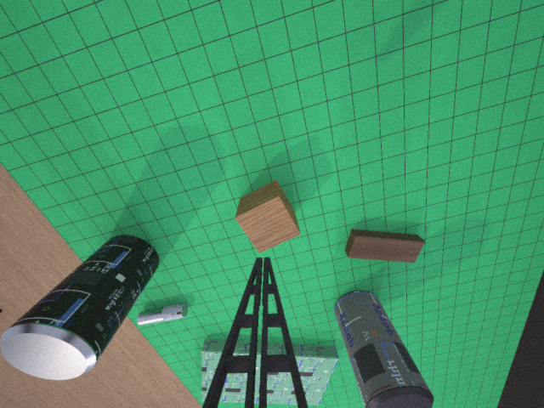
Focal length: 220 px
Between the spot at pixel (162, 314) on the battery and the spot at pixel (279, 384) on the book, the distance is 239 mm.
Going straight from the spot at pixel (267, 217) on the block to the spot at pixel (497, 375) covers 573 mm.
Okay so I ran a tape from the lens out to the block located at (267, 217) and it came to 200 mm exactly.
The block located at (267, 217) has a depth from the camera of 200 mm.
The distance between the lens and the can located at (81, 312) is 168 mm.
